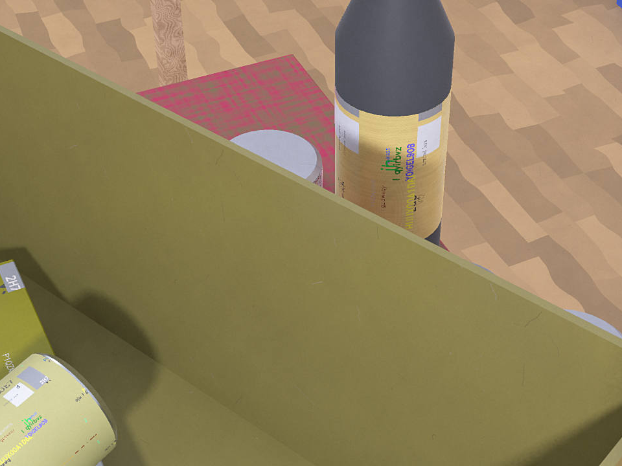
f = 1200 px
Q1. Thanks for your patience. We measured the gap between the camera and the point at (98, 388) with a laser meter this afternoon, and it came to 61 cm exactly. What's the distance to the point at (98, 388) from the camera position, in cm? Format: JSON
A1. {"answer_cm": 61}

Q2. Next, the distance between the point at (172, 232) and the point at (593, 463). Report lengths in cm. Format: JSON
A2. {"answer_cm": 21.5}

